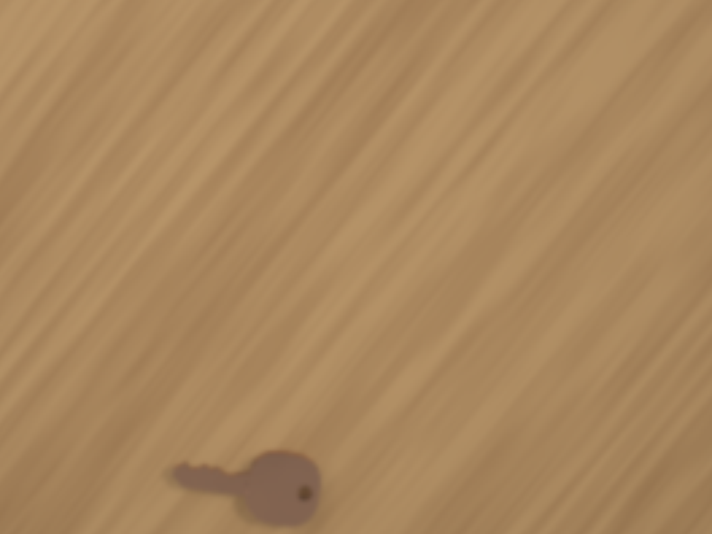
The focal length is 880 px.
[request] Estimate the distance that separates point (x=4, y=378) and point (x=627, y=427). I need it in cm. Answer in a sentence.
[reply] It's about 16.7 cm.
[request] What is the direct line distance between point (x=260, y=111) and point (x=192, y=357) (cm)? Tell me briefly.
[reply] 6.7 cm or so.
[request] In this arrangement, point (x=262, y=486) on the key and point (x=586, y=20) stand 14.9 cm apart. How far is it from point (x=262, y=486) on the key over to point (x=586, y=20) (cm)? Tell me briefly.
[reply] 14.9 cm
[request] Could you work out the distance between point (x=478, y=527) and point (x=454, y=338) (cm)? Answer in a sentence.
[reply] I get 5.2 cm.
